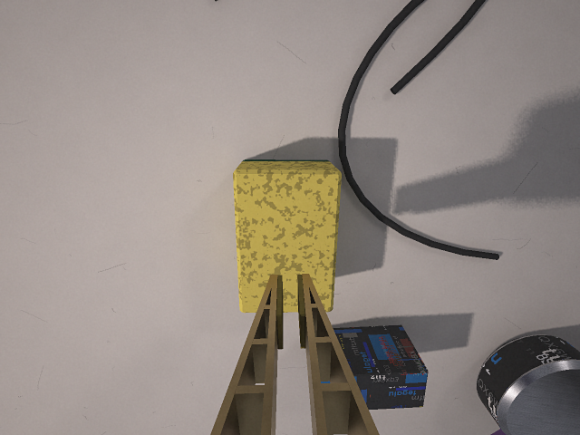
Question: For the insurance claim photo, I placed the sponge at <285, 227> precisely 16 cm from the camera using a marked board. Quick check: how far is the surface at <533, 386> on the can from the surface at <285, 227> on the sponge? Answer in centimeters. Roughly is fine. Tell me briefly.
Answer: Straight line: 20 cm.

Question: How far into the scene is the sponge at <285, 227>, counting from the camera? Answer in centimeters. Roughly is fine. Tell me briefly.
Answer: It's 16 cm away.

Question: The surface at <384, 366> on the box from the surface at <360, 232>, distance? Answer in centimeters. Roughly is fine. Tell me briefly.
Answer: I get 8 cm.

